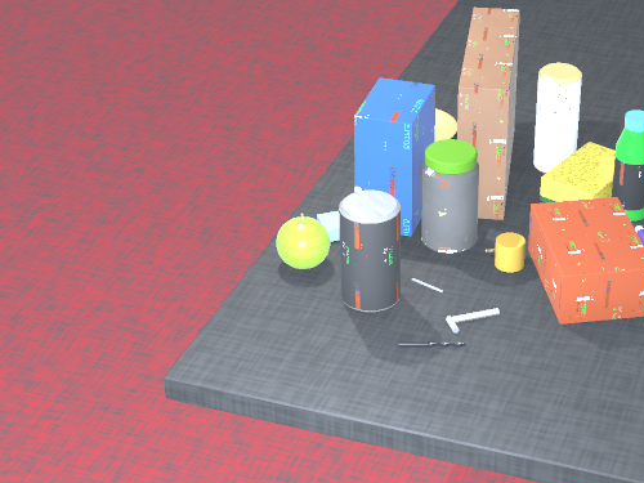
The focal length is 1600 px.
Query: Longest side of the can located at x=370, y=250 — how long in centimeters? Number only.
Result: 13
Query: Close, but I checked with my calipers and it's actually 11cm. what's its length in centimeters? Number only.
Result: 11
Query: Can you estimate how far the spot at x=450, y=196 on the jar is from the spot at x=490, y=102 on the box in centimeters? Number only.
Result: 10
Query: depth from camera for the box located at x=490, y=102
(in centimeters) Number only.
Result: 151
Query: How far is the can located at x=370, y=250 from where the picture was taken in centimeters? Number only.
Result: 141
